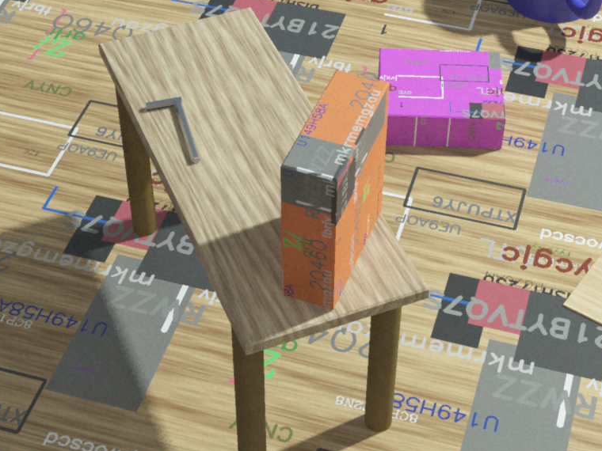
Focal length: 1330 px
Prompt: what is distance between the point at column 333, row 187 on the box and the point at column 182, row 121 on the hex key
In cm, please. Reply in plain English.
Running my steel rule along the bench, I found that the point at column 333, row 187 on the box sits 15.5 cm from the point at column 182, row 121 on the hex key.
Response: It's 15.5 cm.

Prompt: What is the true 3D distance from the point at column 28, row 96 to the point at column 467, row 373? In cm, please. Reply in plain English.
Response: Straight line: 34.8 cm.

